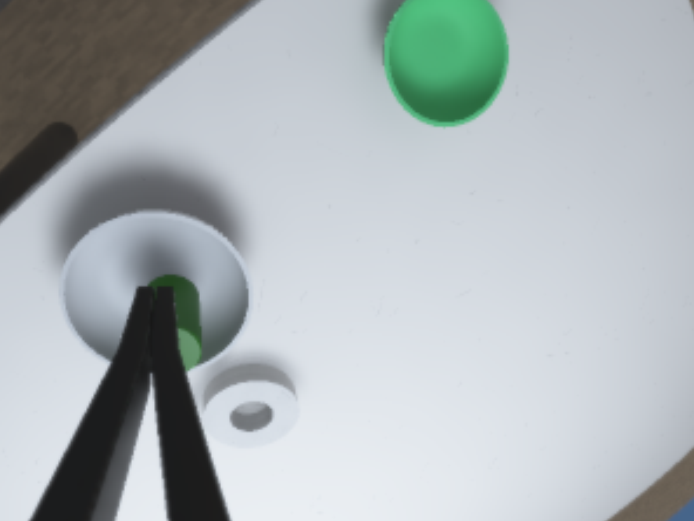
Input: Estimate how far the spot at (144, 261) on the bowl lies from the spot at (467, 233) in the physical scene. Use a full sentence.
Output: The direct distance between the spot at (144, 261) on the bowl and the spot at (467, 233) works out to 22 centimetres.
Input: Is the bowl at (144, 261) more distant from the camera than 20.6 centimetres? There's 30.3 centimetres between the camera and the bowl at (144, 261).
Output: yes
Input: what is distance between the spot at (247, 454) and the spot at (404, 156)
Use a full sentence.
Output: Measured point to point, the spot at (247, 454) and the spot at (404, 156) are 26.8 centimetres apart.
